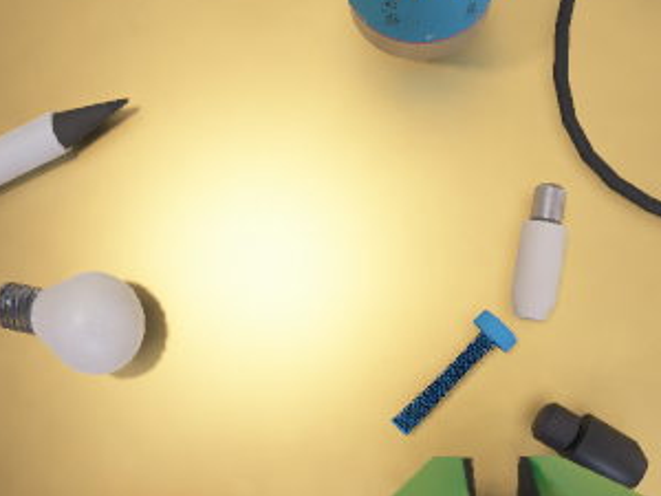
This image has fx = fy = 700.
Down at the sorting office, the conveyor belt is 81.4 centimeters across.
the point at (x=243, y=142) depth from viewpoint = 24.7 centimeters.
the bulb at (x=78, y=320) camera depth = 21.1 centimeters.
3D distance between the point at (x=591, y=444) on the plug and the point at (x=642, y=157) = 10.4 centimeters.
